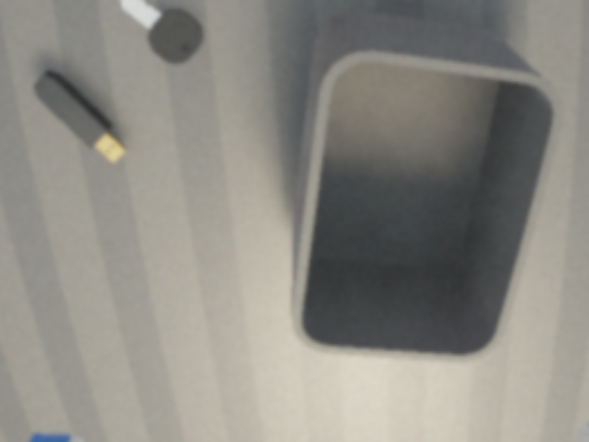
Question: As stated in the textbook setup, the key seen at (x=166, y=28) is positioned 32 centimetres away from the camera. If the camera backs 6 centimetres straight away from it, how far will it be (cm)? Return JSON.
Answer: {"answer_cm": 38}

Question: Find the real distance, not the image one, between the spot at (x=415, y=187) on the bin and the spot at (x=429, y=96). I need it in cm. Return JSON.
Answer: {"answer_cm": 4.6}

